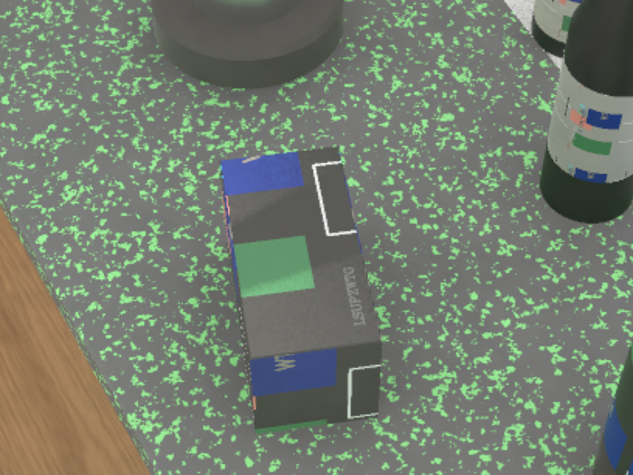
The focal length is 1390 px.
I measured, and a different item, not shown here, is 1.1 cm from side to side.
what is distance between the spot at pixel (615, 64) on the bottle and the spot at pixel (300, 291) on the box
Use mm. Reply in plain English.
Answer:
The Euclidean distance from the spot at pixel (615, 64) on the bottle to the spot at pixel (300, 291) on the box measures 213mm.
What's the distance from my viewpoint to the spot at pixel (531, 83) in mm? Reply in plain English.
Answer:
The camera sees the spot at pixel (531, 83) at a depth of 949mm.
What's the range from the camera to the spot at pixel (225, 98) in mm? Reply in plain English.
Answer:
The z-distance from the camera to the spot at pixel (225, 98) is 942mm.
